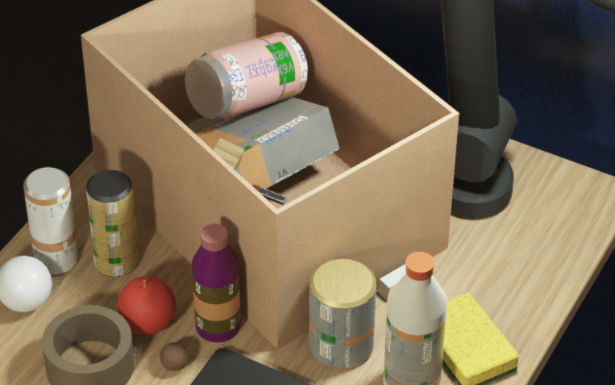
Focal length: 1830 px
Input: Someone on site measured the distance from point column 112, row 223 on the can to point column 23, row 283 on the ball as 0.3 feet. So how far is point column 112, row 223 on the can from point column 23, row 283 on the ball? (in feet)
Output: 0.3
